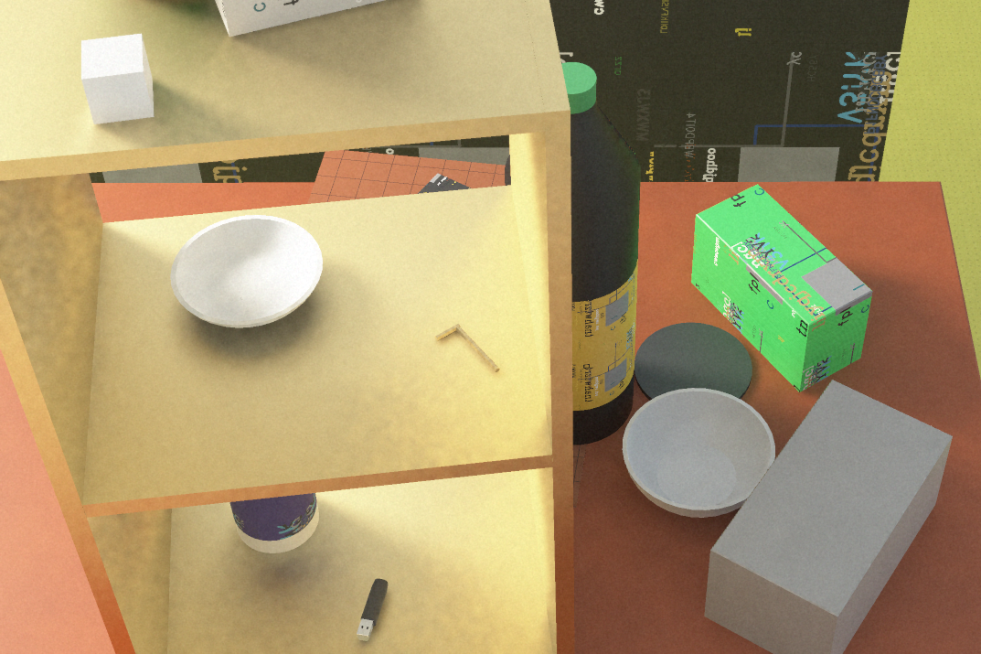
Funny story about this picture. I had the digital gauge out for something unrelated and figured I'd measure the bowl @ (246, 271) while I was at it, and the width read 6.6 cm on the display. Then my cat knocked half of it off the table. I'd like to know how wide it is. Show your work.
Physical size = 6.6 cm (from the question)
There's nothing to calculate: the width is 6.6 cm.
